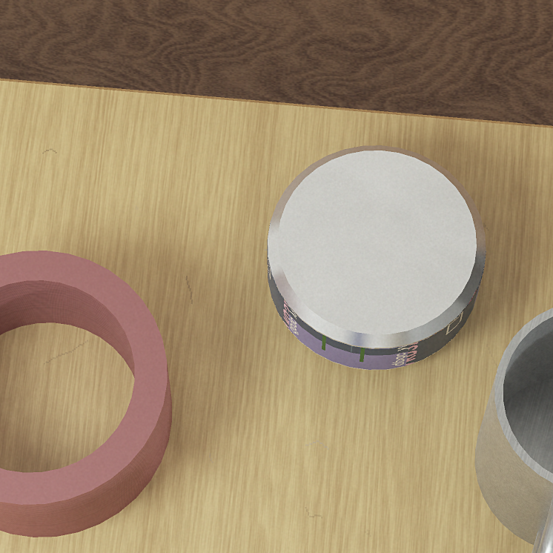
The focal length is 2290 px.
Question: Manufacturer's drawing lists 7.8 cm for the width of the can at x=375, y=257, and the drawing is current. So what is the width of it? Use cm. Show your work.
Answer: Actual size = 7.8 cm (given)
No estimate is needed, so the answer is 7.8 cm.
